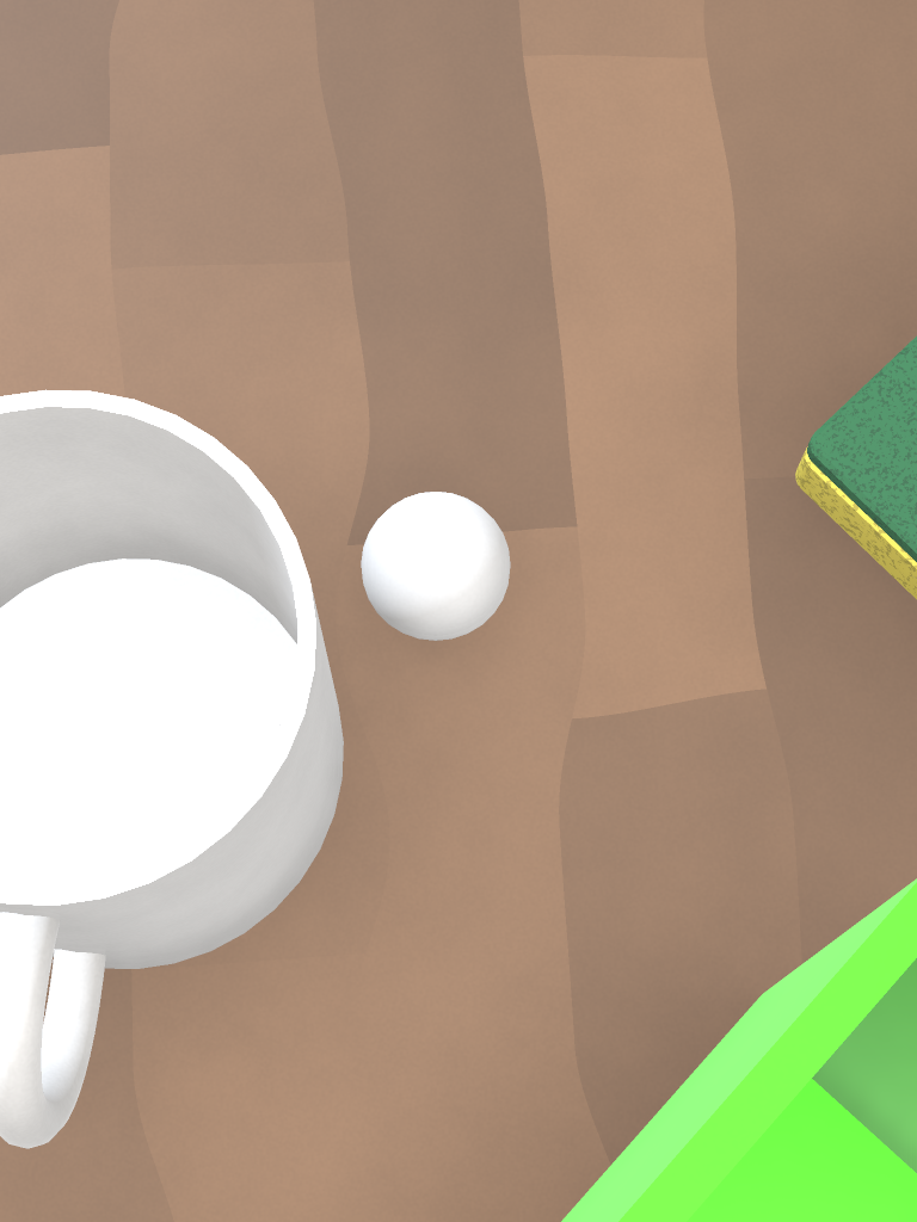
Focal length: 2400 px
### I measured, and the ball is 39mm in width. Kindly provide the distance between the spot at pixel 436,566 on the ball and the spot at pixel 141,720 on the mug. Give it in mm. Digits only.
93

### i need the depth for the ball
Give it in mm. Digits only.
620

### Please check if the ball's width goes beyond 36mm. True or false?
true

